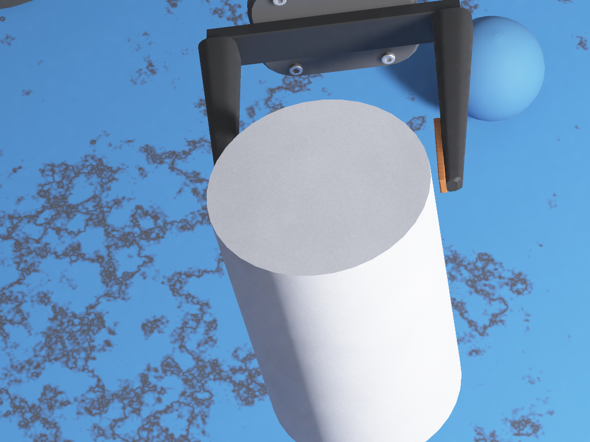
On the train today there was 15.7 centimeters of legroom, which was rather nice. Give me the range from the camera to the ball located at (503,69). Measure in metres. 0.834
